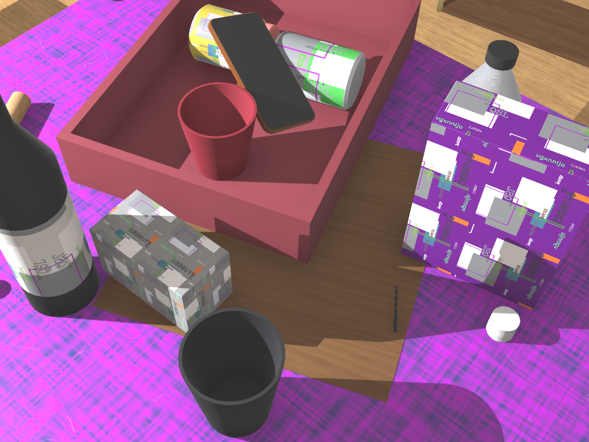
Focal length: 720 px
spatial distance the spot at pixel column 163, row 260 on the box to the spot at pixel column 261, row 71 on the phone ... 0.282 m.
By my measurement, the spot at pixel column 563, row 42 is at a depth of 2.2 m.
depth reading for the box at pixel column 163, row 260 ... 0.691 m.
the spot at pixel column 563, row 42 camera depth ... 2.2 m.
